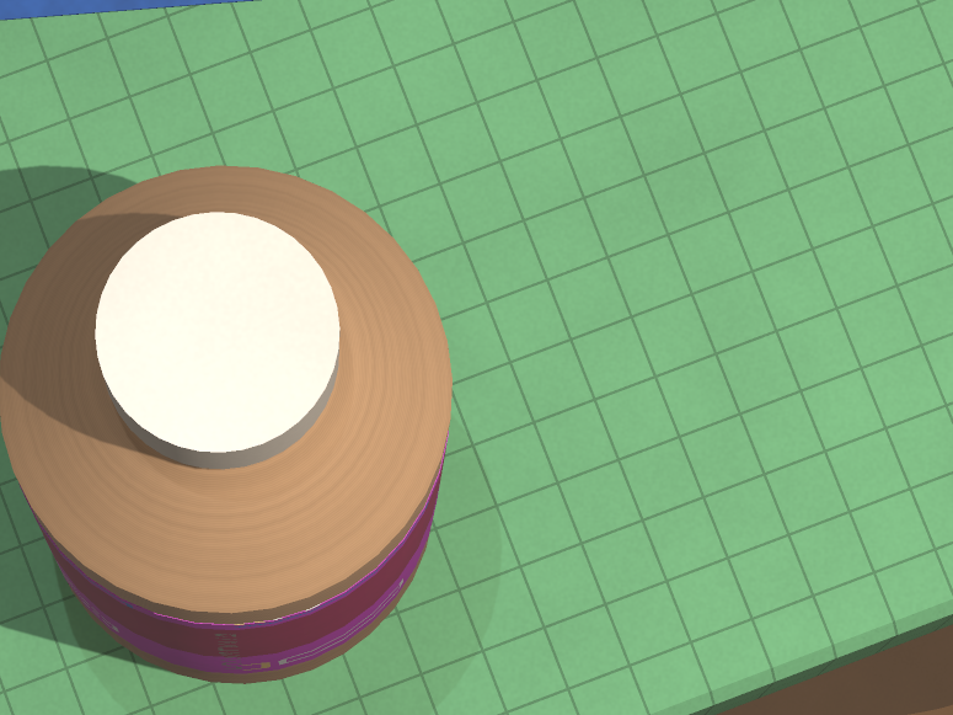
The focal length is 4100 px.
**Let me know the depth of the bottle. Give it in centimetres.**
50

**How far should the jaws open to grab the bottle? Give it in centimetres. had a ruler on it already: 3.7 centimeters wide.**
3.7

